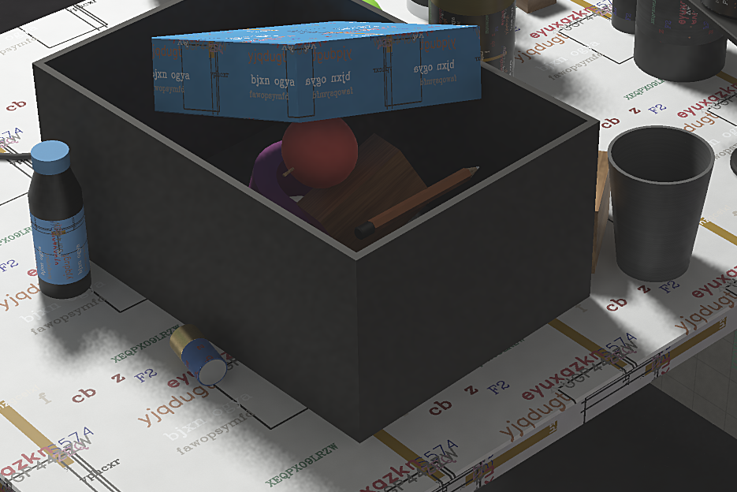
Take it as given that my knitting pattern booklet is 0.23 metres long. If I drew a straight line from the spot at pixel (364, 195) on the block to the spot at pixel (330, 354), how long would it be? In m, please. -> 0.14 metres
